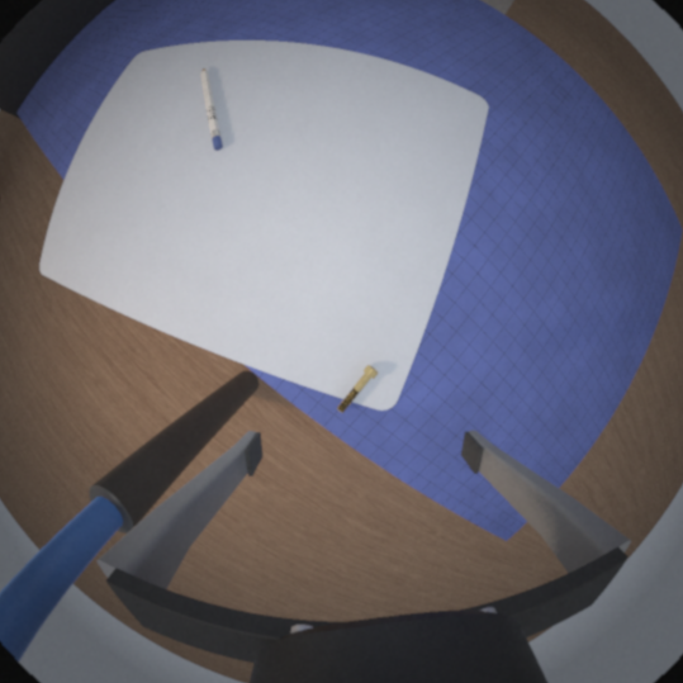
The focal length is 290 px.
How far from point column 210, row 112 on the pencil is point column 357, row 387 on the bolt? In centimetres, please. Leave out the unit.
32.4
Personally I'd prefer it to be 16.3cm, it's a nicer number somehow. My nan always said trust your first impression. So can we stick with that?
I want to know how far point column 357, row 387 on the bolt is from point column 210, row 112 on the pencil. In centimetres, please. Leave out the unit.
32.4
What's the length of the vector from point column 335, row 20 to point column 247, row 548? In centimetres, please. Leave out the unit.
177.2
